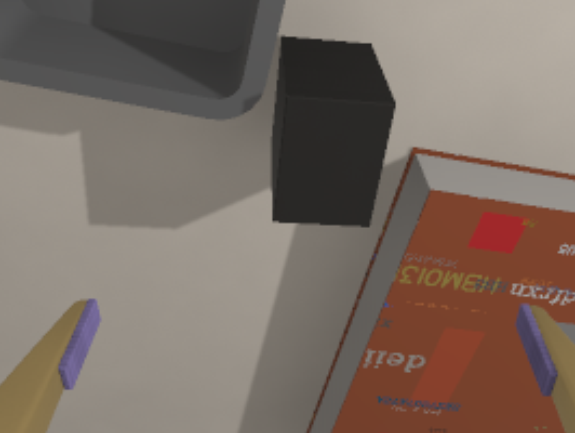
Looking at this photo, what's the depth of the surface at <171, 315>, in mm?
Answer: 278 mm
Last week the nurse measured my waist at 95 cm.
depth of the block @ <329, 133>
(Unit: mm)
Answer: 170 mm
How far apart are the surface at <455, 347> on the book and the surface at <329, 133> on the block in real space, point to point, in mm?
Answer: 127 mm
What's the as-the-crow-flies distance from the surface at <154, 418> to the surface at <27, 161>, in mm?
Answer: 159 mm
